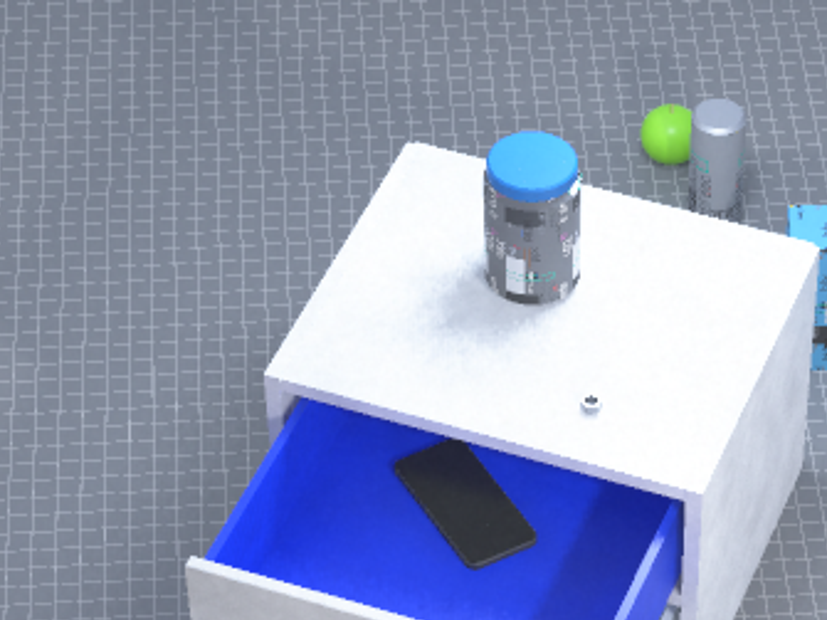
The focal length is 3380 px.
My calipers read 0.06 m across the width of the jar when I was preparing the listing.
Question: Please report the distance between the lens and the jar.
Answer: 2.15 m

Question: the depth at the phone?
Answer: 2.22 m

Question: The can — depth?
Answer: 2.52 m

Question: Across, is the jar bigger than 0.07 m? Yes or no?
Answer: no

